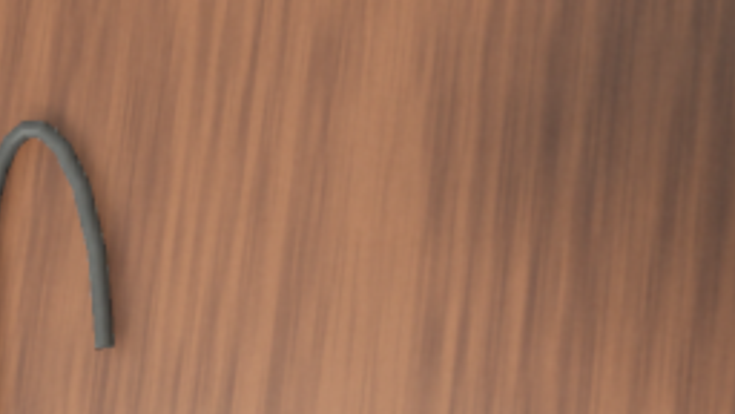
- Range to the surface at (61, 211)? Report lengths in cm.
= 23.9
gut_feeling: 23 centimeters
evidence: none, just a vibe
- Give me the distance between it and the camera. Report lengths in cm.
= 23.9
